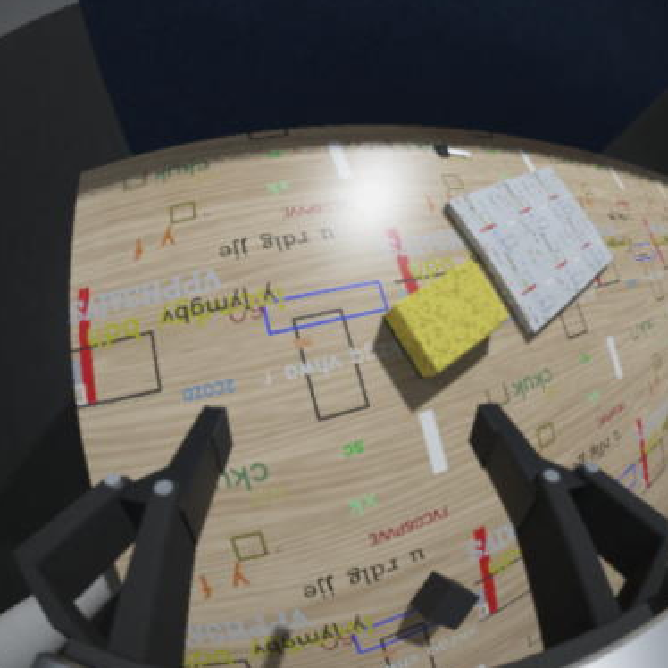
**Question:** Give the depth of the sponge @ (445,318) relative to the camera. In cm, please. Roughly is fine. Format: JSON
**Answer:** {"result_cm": 28}

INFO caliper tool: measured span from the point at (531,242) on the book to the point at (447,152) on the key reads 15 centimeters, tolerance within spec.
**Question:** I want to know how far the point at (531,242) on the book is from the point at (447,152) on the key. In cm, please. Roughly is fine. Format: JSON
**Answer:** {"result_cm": 15}

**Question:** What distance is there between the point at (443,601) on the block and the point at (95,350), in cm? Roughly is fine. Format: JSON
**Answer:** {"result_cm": 35}

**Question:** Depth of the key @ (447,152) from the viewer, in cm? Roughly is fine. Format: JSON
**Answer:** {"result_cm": 38}

